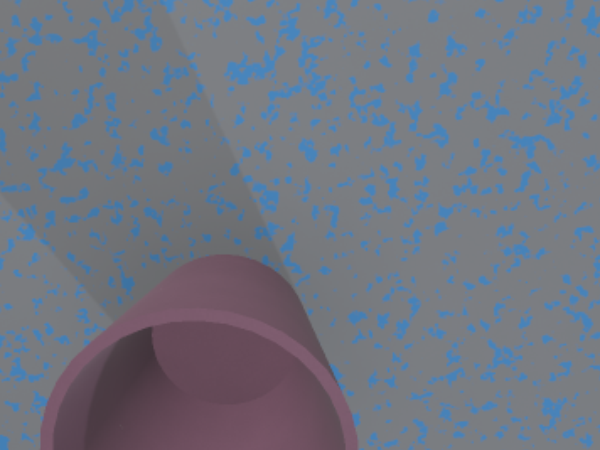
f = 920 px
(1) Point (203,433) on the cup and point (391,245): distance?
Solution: Approximately 8.2 cm.
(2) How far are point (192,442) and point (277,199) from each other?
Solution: I'd say 7.7 cm.
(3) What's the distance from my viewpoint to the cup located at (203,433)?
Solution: 27.7 cm, roughly.
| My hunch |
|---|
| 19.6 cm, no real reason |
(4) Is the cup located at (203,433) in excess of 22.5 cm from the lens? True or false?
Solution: True.
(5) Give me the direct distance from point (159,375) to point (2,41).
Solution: Straight line: 11 cm.
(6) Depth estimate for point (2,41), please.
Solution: It's roughly 27 cm from the lens.
